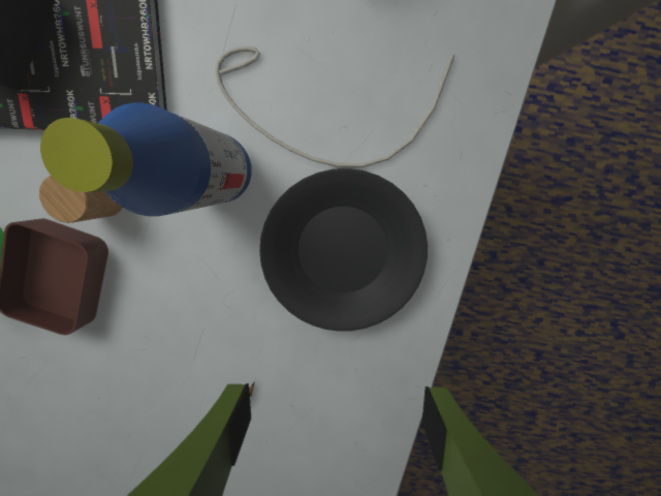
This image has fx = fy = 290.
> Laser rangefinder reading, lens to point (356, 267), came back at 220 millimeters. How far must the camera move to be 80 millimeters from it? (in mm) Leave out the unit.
140
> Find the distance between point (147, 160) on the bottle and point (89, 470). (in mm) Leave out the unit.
335
